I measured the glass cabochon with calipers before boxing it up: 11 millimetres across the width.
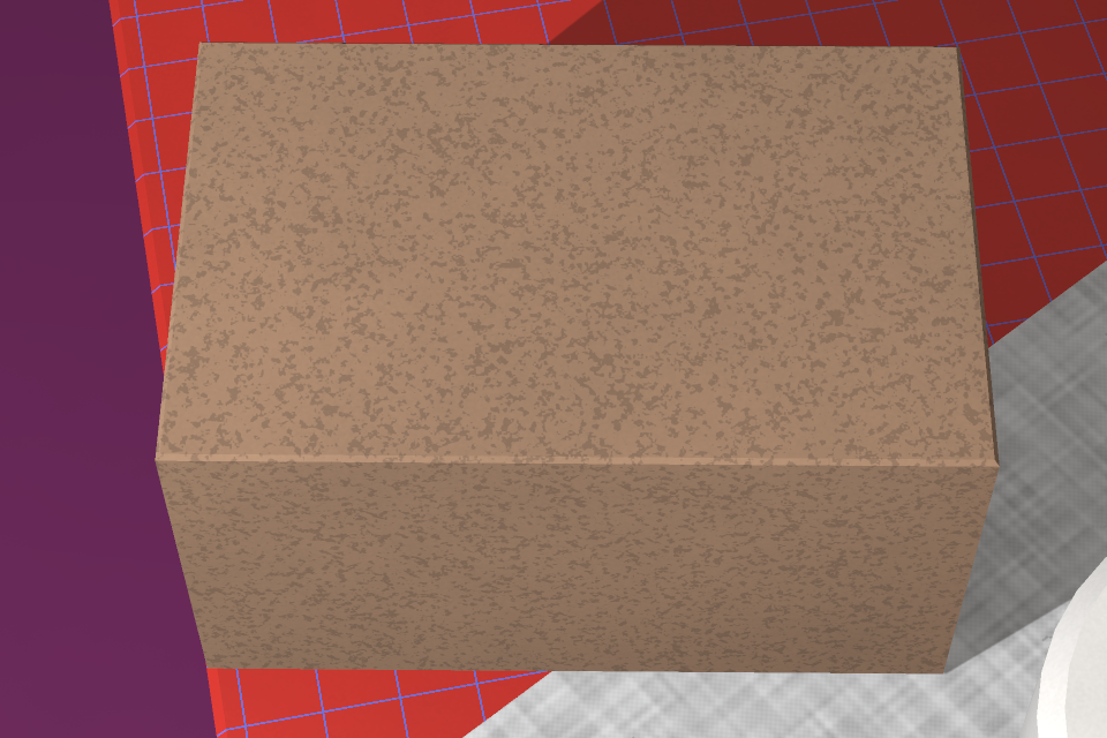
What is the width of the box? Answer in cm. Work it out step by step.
Distance from the camera ≈ 42.8 cm
Opposite edges: (167, 355), (989, 360)
Apparent size = sqrt((989 - 167)^2 + (360 - 355)^2) = 822 px
Focal length ≈ 2650 px
Actual size = distance from the camera * apparent size / focal length = 42.8 * 822 / 2650 = 13.3 cm
